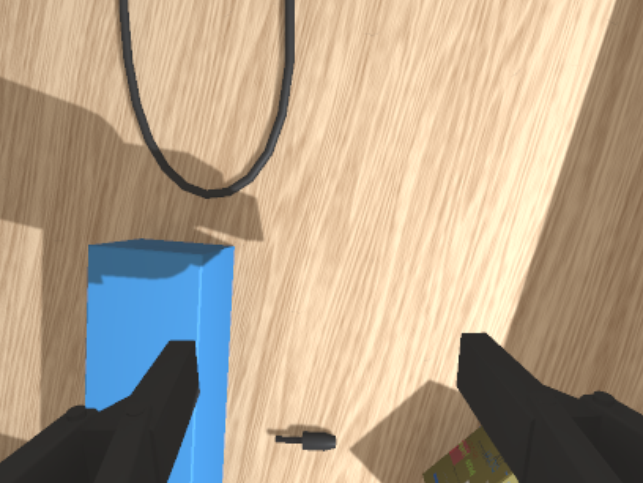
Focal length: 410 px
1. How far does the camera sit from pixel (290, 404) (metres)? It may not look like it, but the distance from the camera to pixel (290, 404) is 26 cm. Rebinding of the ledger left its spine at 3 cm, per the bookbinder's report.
0.26 m.
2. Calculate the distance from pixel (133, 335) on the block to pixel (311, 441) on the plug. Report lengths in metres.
0.124 m.
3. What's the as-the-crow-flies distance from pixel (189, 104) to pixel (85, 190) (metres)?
0.09 m.
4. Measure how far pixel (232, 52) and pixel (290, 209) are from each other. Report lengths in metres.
0.101 m.
